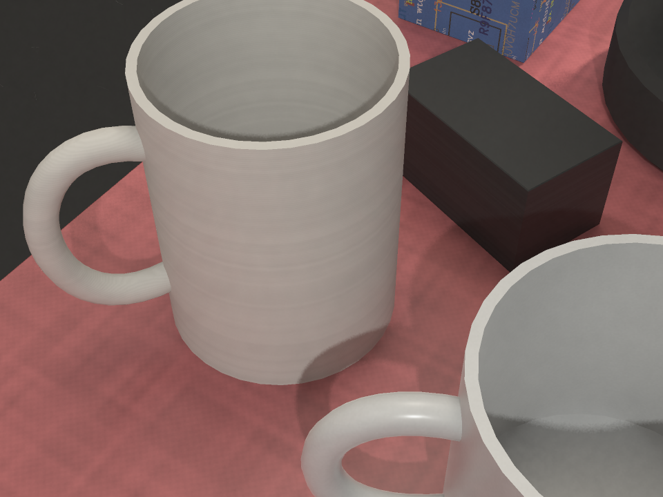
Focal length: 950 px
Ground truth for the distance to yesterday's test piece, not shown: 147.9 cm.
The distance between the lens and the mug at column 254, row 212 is 24.8 cm.
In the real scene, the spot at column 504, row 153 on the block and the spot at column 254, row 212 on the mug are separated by 10.7 cm, point to point.
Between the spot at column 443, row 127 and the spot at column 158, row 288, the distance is 11.3 cm.
